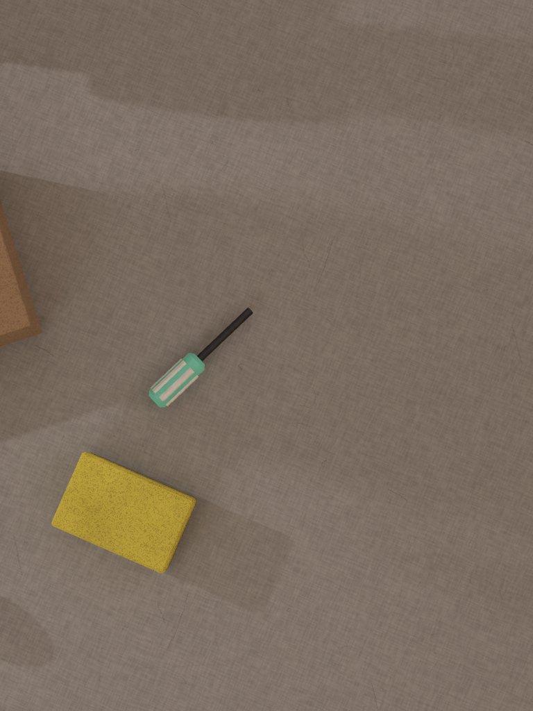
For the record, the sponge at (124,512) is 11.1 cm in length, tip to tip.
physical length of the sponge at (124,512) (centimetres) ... 11.1
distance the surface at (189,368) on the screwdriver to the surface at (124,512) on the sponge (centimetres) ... 14.2
